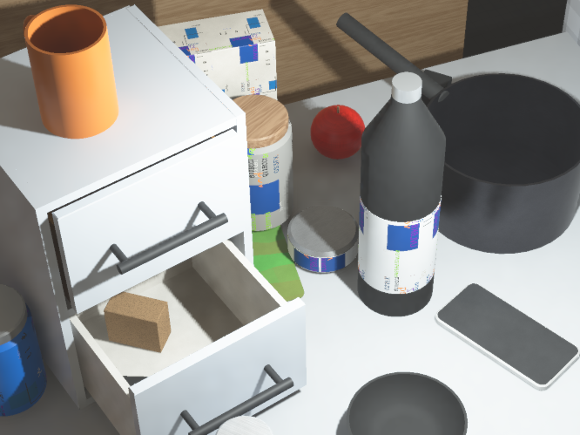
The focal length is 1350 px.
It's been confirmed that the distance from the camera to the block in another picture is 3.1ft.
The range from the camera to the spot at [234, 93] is 5.3ft.
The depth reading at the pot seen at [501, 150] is 5.7ft.
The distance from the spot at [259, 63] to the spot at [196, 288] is 0.9ft.
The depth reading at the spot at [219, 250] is 4.9ft.
